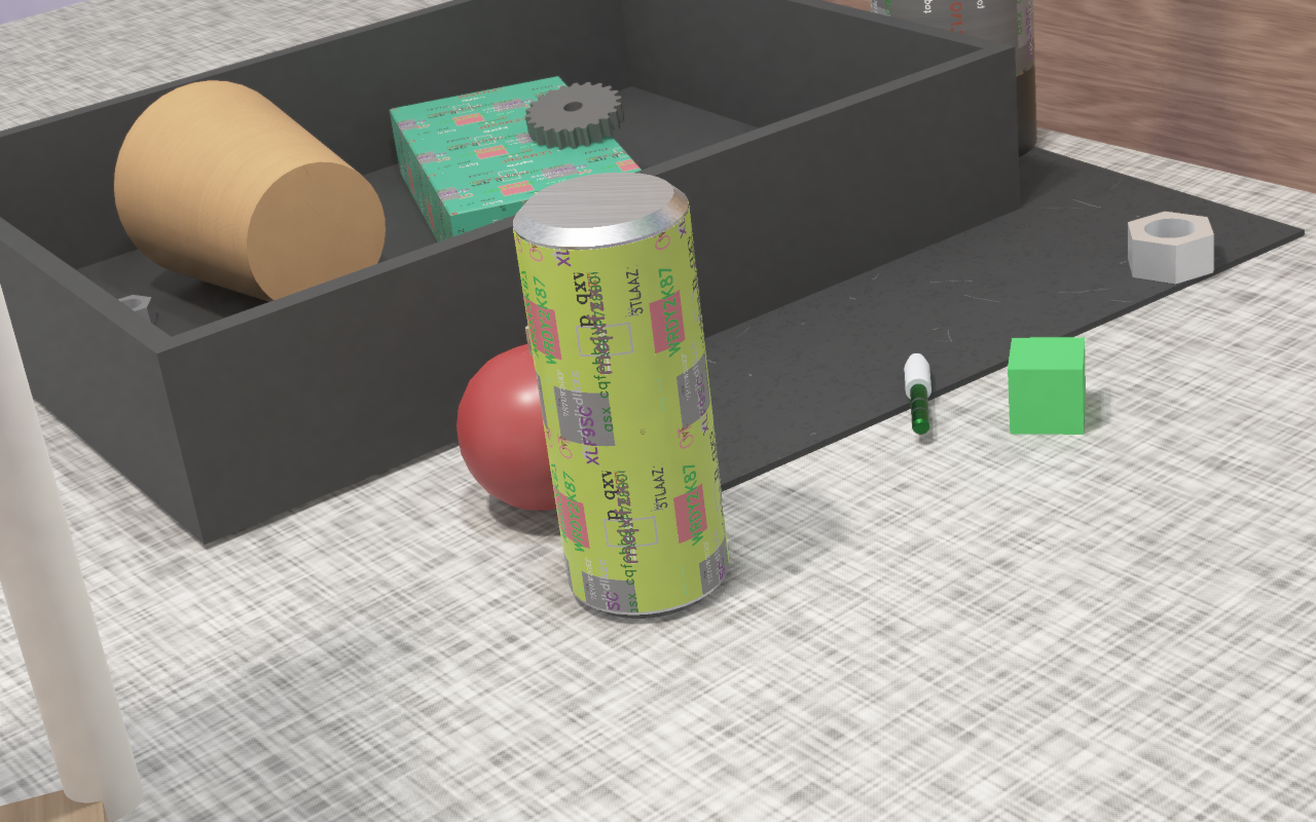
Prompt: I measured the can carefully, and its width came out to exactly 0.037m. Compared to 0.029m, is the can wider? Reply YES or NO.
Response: YES

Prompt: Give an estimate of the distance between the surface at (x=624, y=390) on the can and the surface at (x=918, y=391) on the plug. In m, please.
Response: 0.124

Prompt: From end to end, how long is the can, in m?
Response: 0.1

